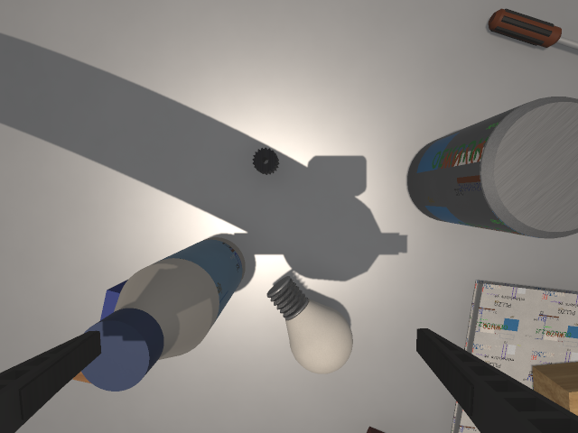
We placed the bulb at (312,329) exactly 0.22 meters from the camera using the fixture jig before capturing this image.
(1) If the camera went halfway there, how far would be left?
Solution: 0.11 meters.
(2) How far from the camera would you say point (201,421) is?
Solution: Roughly 0.276 meters.
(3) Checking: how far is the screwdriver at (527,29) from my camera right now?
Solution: Roughly 0.23 meters.
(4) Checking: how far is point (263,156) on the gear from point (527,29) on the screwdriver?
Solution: Roughly 0.234 meters.
